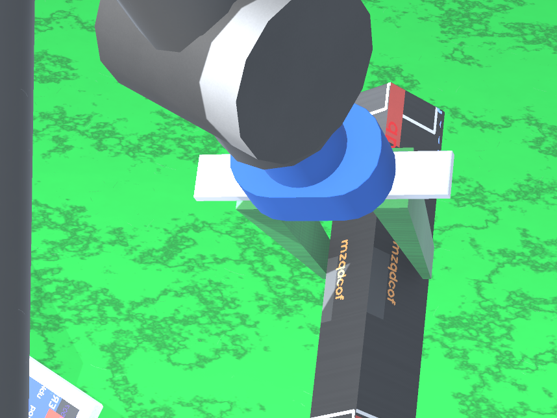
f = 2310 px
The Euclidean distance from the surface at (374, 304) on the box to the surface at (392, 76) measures 261.9cm.
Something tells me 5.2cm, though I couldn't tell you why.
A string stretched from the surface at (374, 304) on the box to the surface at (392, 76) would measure 261.9cm.
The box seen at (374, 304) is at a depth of 121.7cm.
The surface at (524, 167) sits 357.6cm from the camera.
